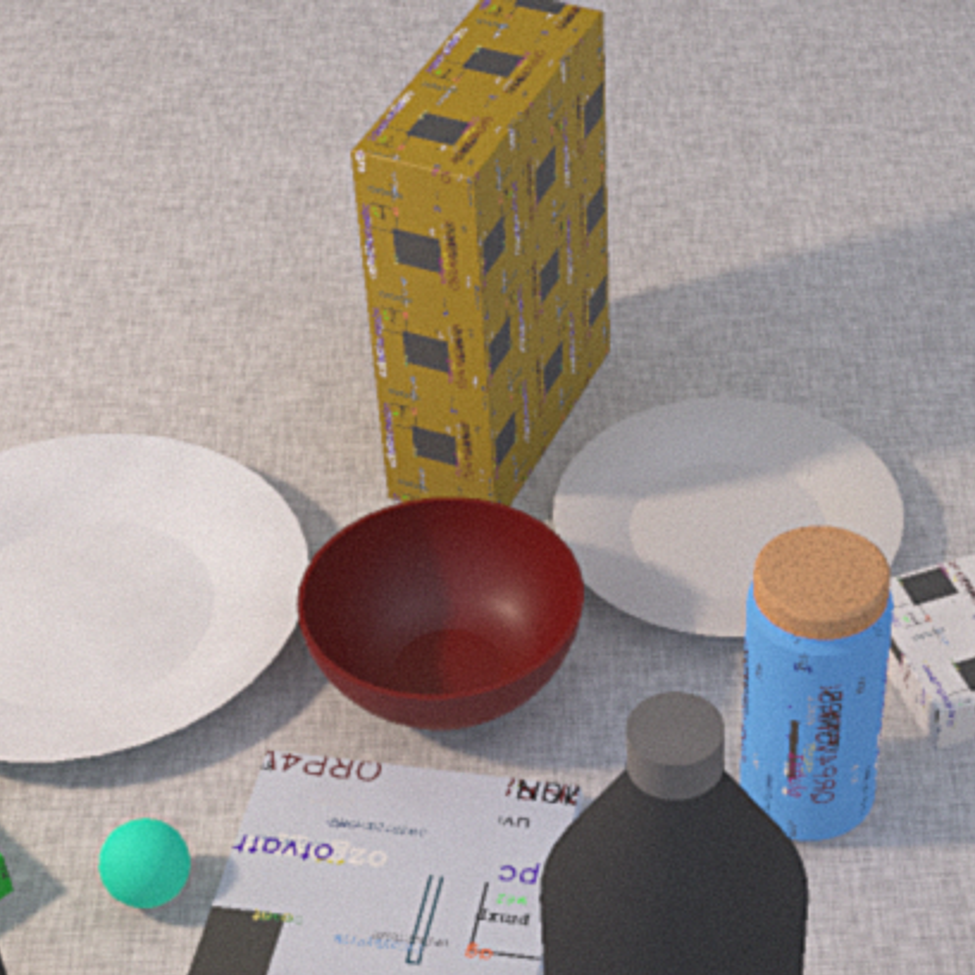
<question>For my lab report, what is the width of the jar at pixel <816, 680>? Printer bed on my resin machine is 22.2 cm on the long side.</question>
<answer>6.1 cm</answer>
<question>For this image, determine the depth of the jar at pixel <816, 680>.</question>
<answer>99.8 cm</answer>
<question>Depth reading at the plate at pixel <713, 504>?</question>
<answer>123.6 cm</answer>
